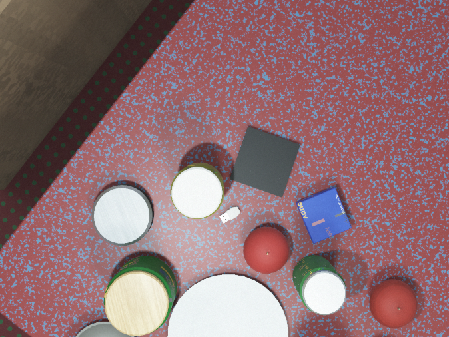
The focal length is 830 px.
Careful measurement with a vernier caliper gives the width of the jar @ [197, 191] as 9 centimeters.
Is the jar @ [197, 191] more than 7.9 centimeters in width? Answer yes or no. Yes.
